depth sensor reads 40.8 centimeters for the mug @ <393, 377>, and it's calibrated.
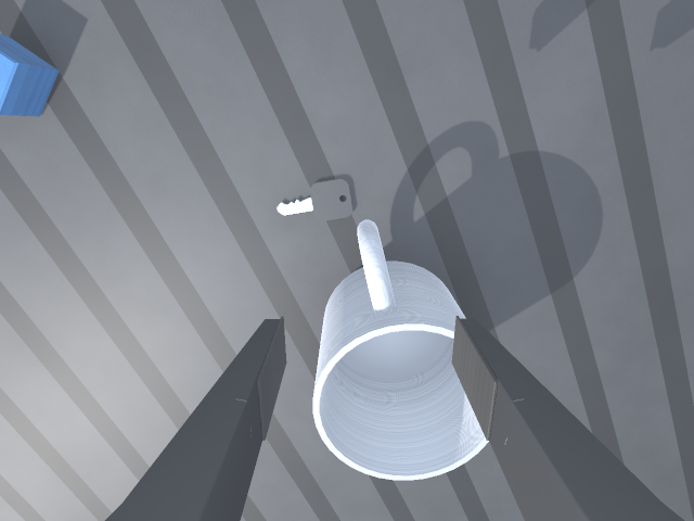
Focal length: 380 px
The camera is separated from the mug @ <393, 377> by 40.8 centimeters.
